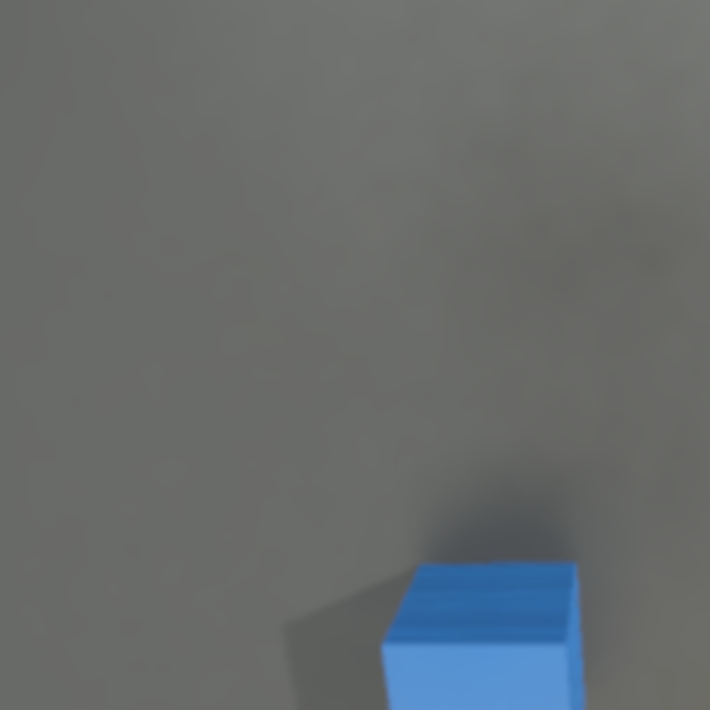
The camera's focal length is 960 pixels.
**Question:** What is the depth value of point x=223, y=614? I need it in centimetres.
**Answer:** Around 20.1cm

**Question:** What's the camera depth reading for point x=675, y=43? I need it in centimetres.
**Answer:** Around 15.3cm

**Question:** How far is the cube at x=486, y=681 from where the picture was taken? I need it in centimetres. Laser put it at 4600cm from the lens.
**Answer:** I think there's been a mix-up: it looks like 15.4cm, not 4600cm.

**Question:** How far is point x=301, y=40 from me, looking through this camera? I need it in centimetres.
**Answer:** Around 16.9cm

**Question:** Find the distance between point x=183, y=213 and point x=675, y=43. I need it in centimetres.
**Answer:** Around 9cm

